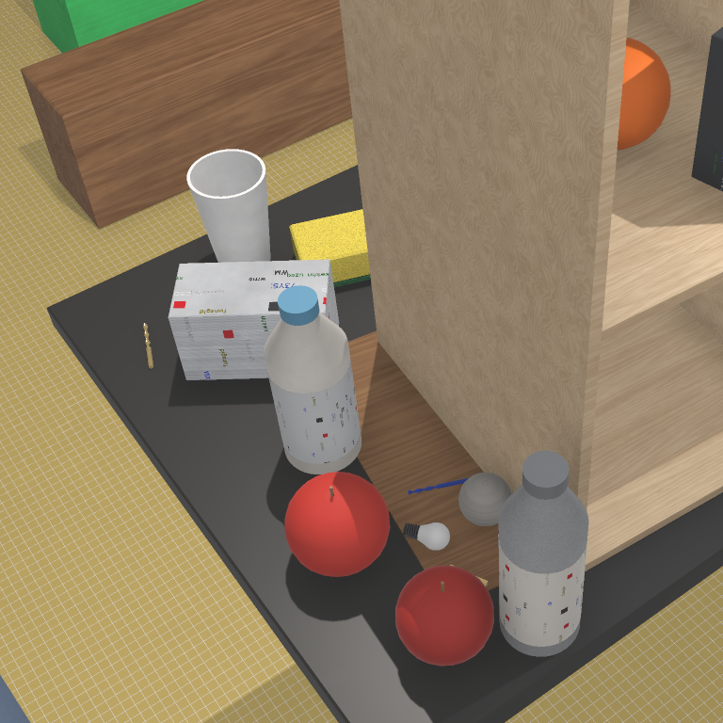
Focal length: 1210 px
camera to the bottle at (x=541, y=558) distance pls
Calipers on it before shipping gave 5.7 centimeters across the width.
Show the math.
Actual size = 5.7 cm (from the question)
Endpoints: (499, 554), (586, 554)
Size in the image = 586 - 499 = 87 px
Distance = focal length × actual size / size in the image = 1210 × 5.7 / 87 = 79.3 cm
